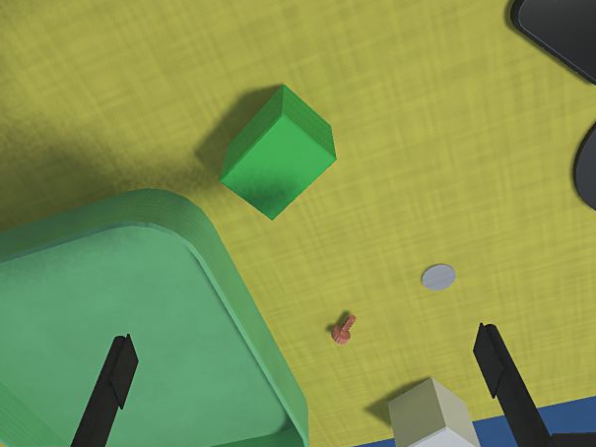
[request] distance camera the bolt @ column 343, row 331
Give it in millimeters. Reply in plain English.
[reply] Roughly 355 mm from the viewpoint.
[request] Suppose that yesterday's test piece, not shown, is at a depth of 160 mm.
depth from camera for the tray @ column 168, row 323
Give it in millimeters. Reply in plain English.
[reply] Roughly 358 mm from the viewpoint.
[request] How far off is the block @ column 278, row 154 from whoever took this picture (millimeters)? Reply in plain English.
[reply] Roughly 231 mm.
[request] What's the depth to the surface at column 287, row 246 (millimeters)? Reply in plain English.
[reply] Around 322 mm.
